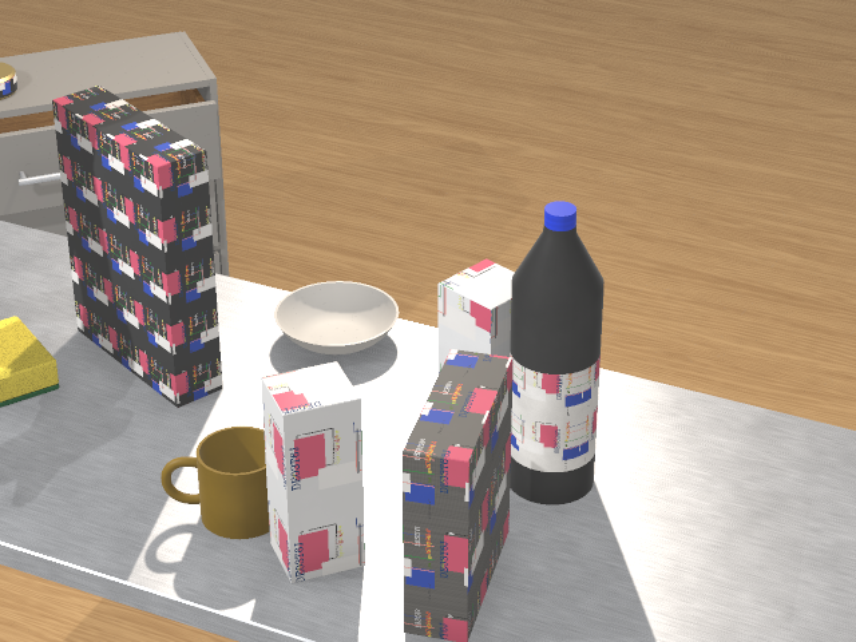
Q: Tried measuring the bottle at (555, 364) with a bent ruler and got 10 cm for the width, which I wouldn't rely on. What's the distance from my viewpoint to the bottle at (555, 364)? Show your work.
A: True size: about 8.6 cm
Edge pixels: (509, 350), (599, 355)
Size in the image = sqrt((599 - 509)^2 + (355 - 350)^2) = 90 px
Focal length: about 1950 px
Depth = focal length * true size / size in the image = 1950 * 8.6 / 90 = 186.3 cm
